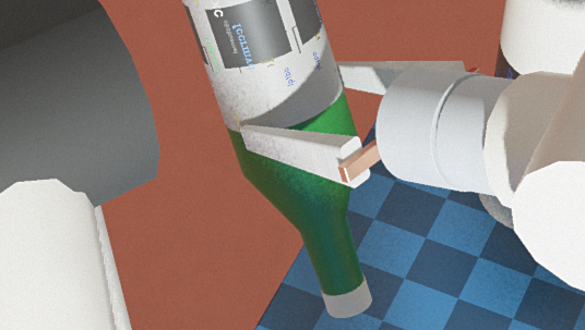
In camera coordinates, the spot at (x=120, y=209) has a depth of 92 in.
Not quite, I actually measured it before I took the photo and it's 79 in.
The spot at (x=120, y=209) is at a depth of 79 in.
